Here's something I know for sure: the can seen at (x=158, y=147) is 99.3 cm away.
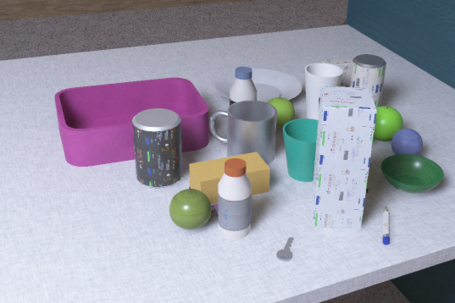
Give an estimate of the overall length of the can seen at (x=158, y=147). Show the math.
Distance ≈ 99.3 cm (your figure)
Edges: (156, 108), (158, 187)
Apparent span = √((158 - 156)² + (187 - 108)²) = 79 px
Focal length ≈ 630 px
Real span = distance · apparent span / focal length = 99.3 · 79 / 630 = 12.5 cm
